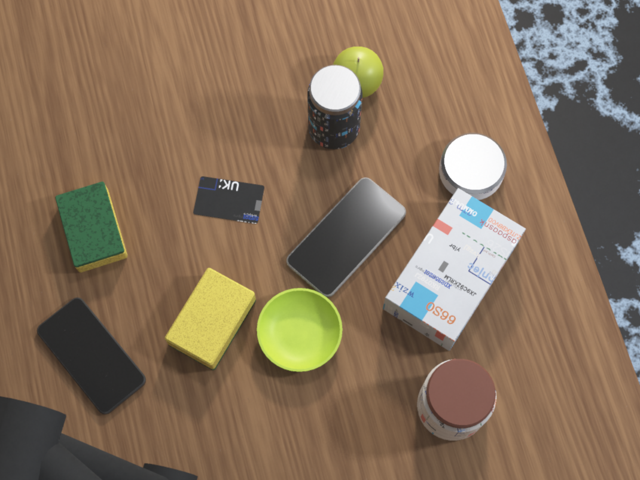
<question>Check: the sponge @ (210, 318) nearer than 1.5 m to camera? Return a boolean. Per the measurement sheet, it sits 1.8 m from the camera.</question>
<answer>False</answer>
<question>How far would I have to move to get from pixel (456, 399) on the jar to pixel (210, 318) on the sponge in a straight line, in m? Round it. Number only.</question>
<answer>0.4</answer>
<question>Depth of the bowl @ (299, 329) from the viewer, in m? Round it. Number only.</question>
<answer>1.8</answer>
